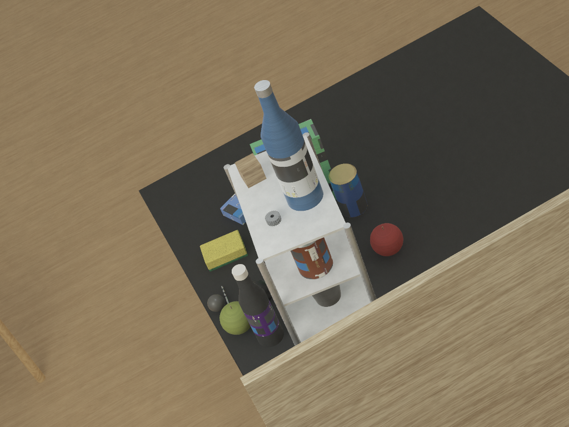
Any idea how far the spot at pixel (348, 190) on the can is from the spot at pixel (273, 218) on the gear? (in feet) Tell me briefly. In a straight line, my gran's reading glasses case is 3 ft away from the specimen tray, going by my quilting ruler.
The distance is about 1.2 ft.
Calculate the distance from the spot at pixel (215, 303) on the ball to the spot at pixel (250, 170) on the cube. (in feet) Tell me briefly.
That's roughly 1.2 ft.
